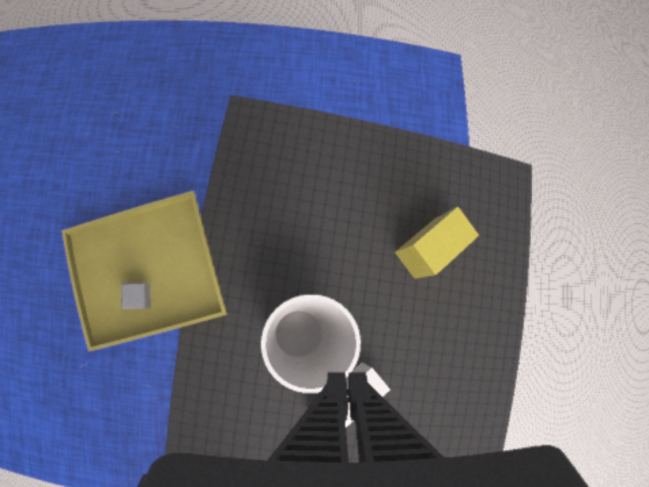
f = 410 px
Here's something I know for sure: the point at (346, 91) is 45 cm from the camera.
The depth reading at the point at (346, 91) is 45 cm.
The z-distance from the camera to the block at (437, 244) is 38 cm.
